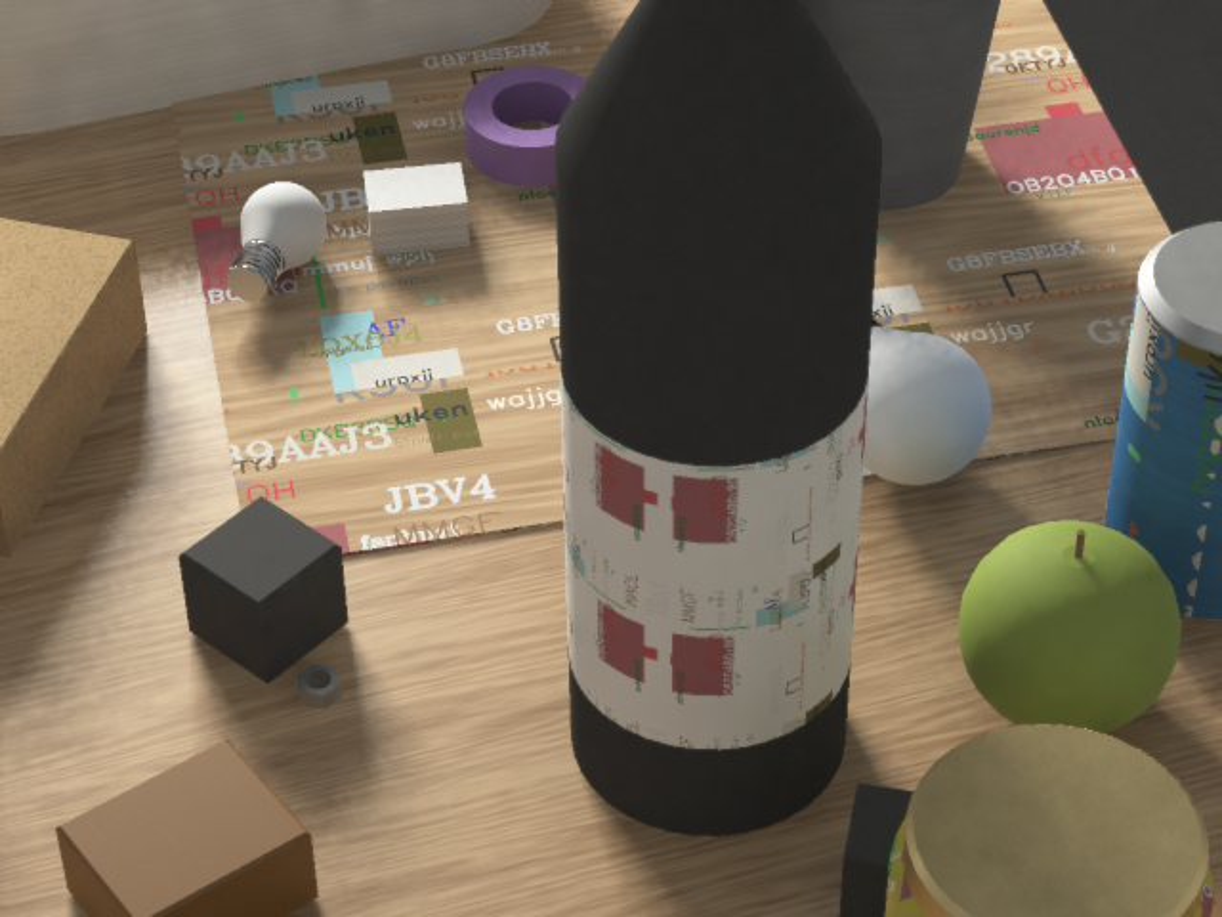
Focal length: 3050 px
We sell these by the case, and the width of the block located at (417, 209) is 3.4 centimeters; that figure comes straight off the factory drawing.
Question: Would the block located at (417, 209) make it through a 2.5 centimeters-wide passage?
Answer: Nope.

